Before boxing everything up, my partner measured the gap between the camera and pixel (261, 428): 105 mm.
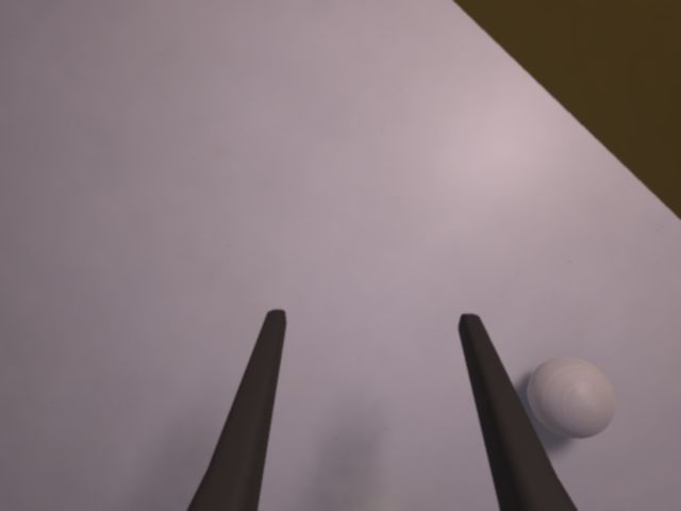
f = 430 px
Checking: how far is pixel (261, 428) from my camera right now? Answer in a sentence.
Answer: The range from the camera to pixel (261, 428) is 105 mm.
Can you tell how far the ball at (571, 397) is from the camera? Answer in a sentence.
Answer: The distance between the lens and the ball at (571, 397) is 184 mm.
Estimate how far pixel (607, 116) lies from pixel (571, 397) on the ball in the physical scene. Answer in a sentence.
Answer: Between pixel (571, 397) on the ball and pixel (607, 116), the distance is 457 mm.
